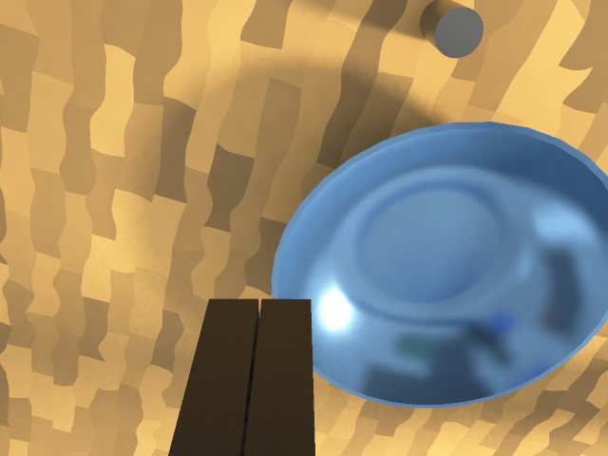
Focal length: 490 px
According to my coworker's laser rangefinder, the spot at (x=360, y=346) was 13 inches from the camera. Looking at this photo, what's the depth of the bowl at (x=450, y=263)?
12.5 inches
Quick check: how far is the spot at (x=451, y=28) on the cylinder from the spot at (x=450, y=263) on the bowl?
6 inches
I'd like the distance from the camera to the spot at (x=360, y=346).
13 inches
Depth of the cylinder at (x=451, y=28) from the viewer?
8.4 inches
